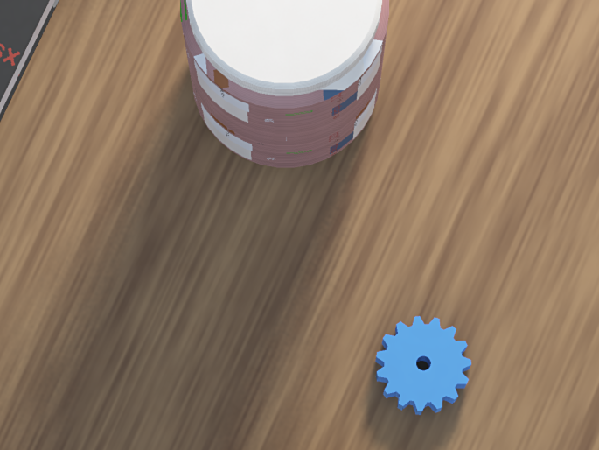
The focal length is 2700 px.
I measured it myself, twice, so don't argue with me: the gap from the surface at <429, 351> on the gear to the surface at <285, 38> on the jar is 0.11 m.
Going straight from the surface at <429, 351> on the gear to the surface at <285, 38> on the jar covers 0.11 m.
